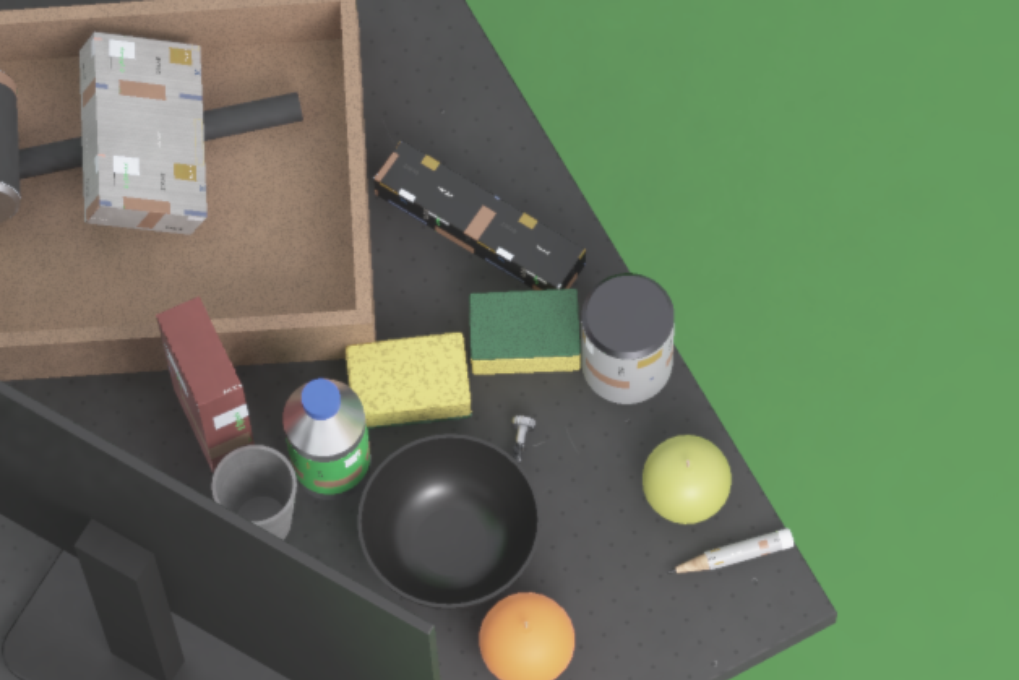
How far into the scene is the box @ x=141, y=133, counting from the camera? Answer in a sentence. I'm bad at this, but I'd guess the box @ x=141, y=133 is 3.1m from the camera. It's 3.62m away.
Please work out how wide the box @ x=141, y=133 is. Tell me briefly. Around 0.1m, I'd say.
